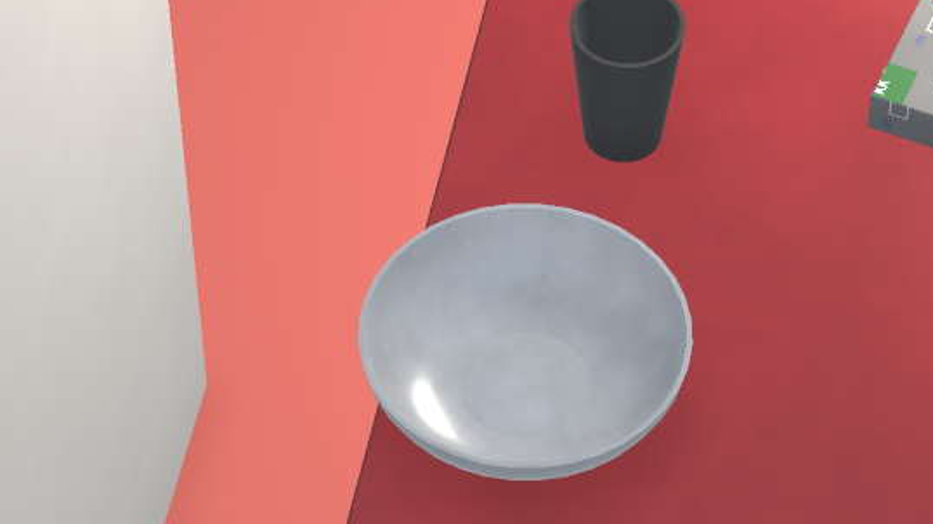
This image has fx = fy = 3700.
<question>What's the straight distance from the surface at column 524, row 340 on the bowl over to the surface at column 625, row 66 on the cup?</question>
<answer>About 0.16 meters, straight-line.</answer>
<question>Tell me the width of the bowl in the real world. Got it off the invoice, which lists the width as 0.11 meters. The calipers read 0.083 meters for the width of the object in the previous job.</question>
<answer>It's 0.11 meters, as stated.</answer>
